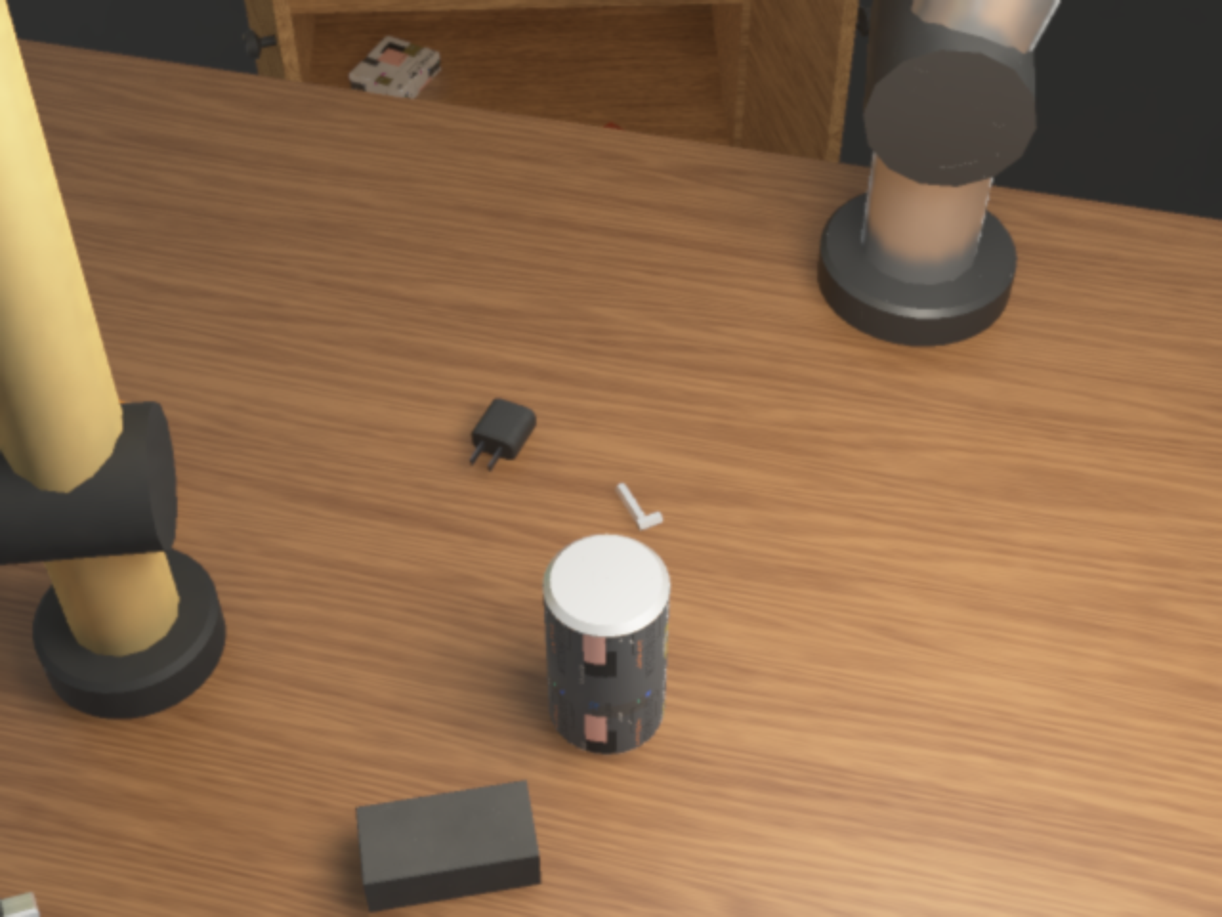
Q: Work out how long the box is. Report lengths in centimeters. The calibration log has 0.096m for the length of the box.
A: You said it's 9.6 cm.
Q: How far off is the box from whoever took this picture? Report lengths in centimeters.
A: Depth: 96.6 cm.
